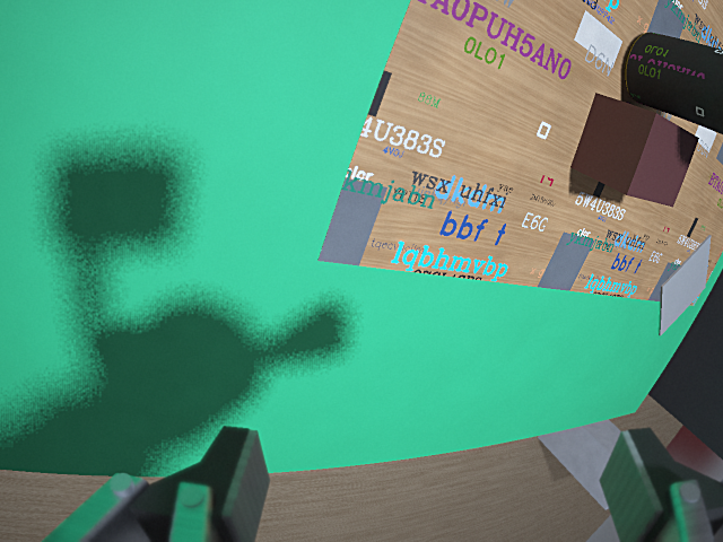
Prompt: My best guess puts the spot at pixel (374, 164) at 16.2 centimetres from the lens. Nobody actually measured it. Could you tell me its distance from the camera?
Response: 23.2 centimetres.

